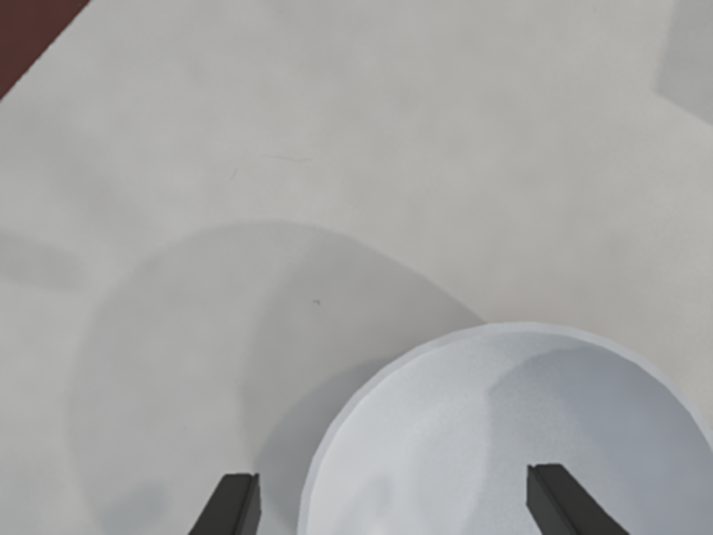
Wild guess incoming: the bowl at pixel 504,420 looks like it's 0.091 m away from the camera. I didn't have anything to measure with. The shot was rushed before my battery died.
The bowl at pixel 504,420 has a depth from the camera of 0.205 m.
